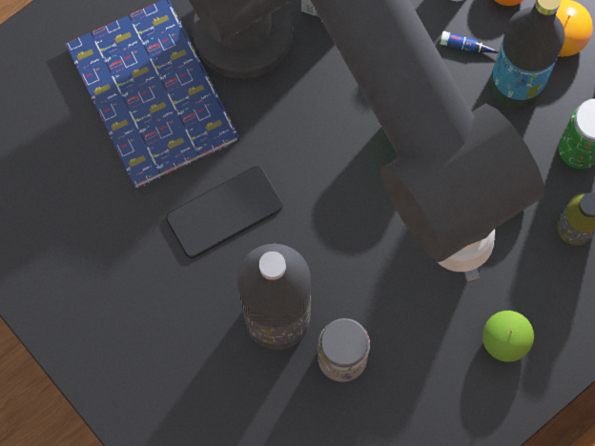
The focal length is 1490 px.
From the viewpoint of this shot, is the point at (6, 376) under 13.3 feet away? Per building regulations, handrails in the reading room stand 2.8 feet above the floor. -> yes
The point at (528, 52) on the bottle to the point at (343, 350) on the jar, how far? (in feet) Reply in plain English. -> 1.5 feet
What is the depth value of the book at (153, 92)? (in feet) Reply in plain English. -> Somewhere near 6.8 feet.
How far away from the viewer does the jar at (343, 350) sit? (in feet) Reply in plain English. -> 6.2 feet from the camera.
